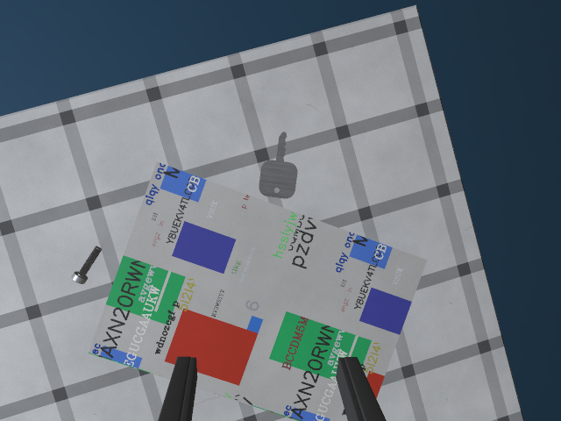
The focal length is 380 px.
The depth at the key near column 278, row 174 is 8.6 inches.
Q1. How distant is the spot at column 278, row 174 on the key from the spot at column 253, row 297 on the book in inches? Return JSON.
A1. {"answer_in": 2.8}

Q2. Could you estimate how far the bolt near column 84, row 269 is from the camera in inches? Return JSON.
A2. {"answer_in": 7.9}

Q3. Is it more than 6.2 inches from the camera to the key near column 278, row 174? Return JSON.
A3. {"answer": true}

